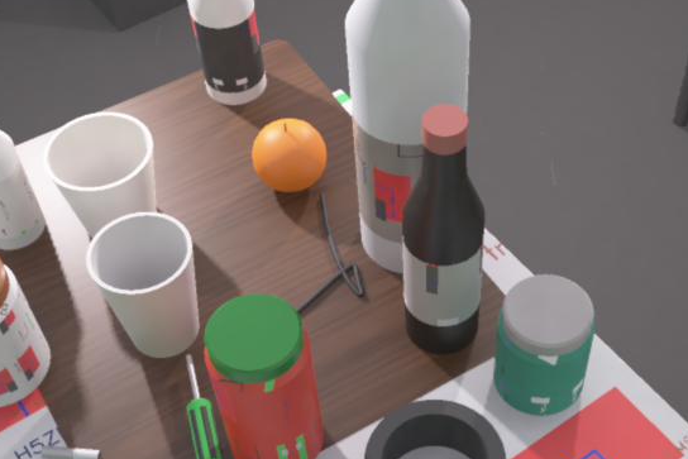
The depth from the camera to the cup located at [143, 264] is 88.6cm.
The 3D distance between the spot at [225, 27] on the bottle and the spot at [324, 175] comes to 15.9cm.
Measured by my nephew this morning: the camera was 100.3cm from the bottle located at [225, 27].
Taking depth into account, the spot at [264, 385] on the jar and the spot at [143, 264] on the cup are 21.8cm apart.
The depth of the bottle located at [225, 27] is 100.3cm.
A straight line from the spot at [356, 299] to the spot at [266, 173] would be 14.1cm long.
